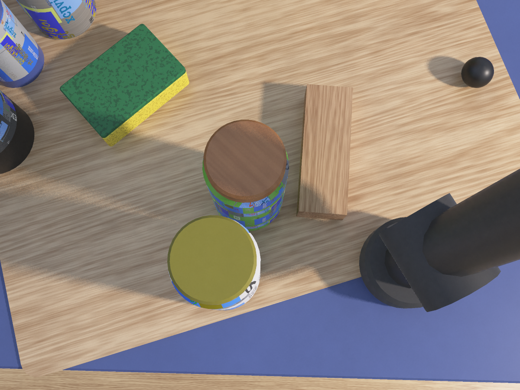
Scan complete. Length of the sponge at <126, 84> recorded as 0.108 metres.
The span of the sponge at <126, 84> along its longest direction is 0.108 metres.
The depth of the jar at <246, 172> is 0.402 metres.
